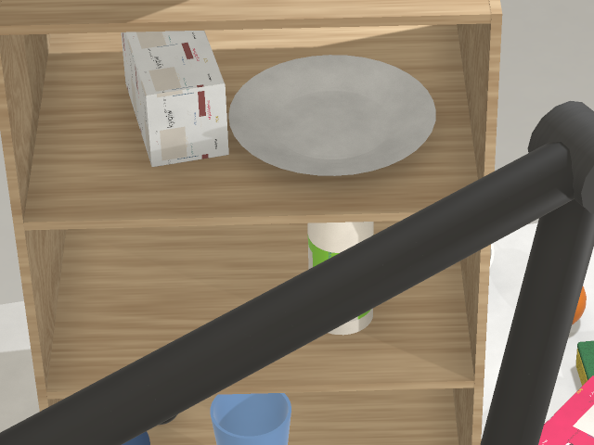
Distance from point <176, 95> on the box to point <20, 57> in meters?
0.13 metres.
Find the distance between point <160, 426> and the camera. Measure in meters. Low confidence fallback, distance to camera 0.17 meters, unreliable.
2.02 metres.
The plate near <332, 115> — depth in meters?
1.77 metres.
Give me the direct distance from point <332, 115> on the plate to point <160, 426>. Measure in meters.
0.43 metres.
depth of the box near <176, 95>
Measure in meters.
1.68 metres.
